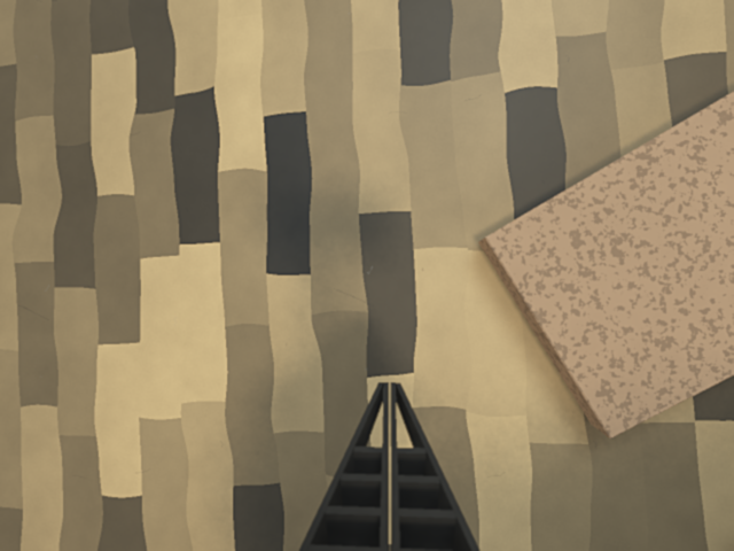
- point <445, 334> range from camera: 23.6cm
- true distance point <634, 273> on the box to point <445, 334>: 10.9cm
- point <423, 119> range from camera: 24.2cm
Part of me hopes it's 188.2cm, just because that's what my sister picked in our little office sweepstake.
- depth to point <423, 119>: 24.2cm
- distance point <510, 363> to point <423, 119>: 16.5cm
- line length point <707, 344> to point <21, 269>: 44.5cm
